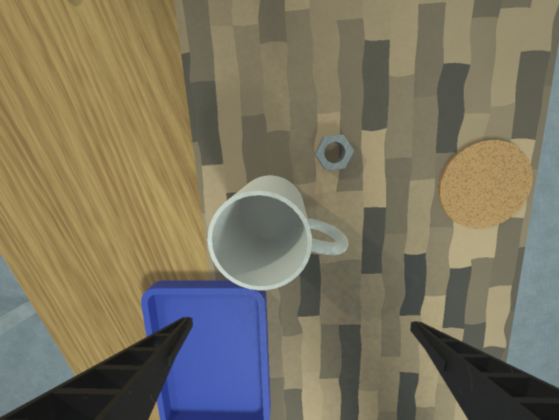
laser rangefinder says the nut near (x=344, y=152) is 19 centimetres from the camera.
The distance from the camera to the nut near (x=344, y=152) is 19 centimetres.
